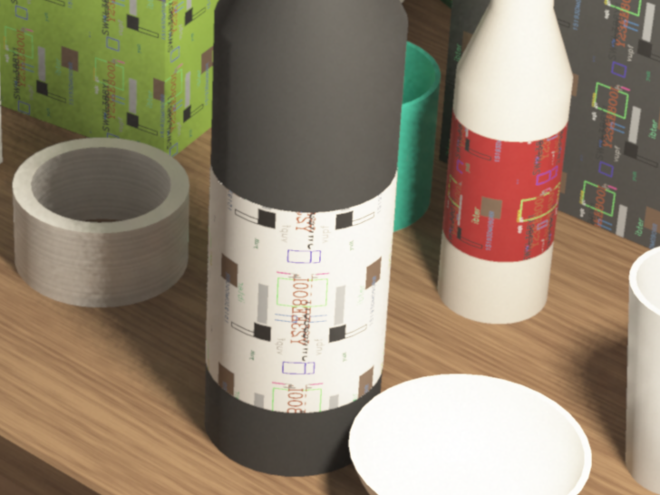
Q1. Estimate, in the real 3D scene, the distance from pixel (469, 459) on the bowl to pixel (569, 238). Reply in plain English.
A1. A string stretched from pixel (469, 459) on the bowl to pixel (569, 238) would measure 217 mm.

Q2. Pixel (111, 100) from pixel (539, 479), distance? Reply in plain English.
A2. Measured point to point, pixel (111, 100) and pixel (539, 479) are 384 mm apart.

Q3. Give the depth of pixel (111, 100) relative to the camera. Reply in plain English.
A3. The camera sees pixel (111, 100) at a depth of 1408 mm.

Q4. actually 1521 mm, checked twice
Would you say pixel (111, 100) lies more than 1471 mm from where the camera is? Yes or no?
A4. Yes

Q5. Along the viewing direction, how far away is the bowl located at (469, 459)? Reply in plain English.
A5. The z-distance from the camera to the bowl located at (469, 459) is 1288 mm.

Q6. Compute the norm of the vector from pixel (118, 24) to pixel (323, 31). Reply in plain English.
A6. In the real scene, pixel (118, 24) and pixel (323, 31) are separated by 377 mm, point to point.

